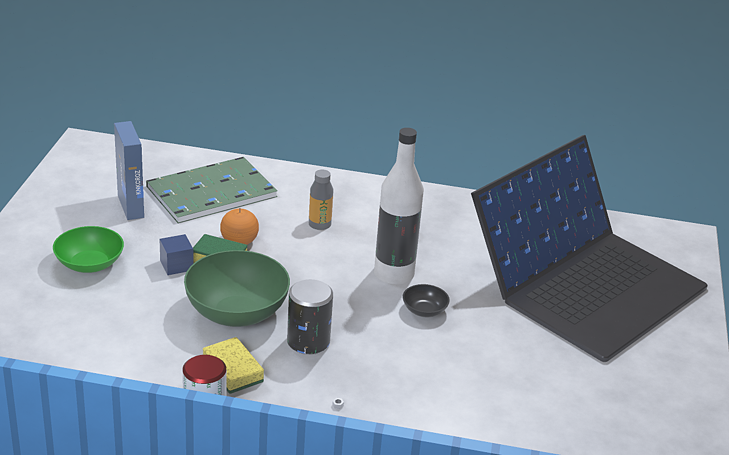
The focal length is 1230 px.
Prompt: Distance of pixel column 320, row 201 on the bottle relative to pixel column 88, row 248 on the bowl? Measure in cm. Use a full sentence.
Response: The direct distance between pixel column 88, row 248 on the bowl and pixel column 320, row 201 on the bottle works out to 45 cm.

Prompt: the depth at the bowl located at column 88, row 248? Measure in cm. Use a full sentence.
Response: The camera depth at the bowl located at column 88, row 248 is 229 cm.

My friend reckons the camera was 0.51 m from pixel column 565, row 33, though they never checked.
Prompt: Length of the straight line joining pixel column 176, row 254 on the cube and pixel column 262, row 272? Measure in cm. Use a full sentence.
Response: The distance from pixel column 176, row 254 on the cube to pixel column 262, row 272 is 16 cm.

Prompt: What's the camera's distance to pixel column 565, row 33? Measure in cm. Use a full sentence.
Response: The depth of pixel column 565, row 33 is 486 cm.

